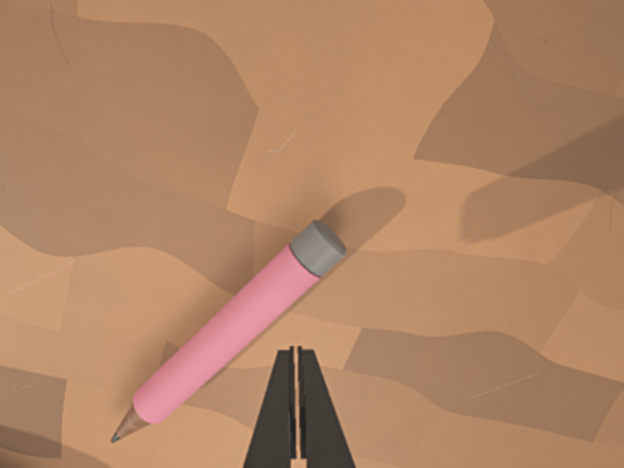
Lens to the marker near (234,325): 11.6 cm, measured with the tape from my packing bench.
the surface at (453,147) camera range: 11.4 cm.
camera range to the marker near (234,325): 11.6 cm.
